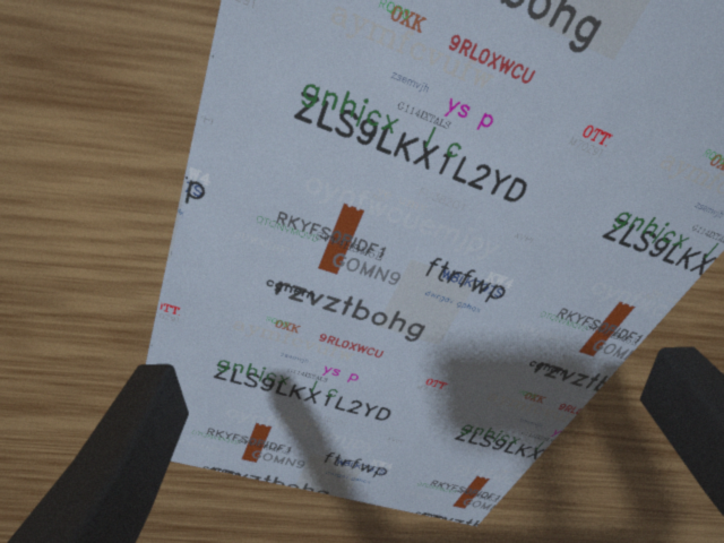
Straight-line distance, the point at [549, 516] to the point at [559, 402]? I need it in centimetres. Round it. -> 9 centimetres
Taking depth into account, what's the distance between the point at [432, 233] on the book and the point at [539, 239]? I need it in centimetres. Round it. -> 3 centimetres
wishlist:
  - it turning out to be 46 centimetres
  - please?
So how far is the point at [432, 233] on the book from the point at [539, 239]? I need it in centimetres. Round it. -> 3 centimetres
